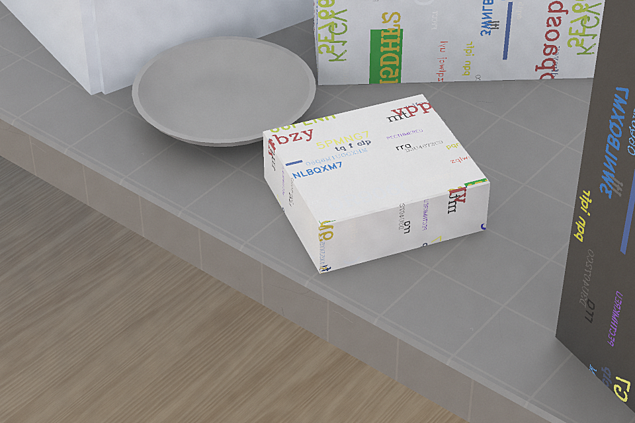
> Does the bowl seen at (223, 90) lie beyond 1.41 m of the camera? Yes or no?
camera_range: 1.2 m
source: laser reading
no
